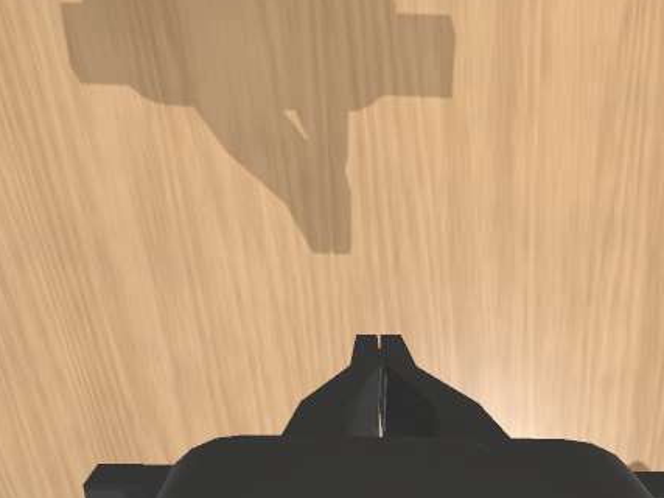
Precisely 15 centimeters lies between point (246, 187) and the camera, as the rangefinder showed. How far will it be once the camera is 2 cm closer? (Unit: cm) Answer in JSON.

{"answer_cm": 13}

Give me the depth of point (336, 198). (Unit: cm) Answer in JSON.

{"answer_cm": 14.9}

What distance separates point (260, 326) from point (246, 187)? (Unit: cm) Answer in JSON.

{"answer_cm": 5.4}

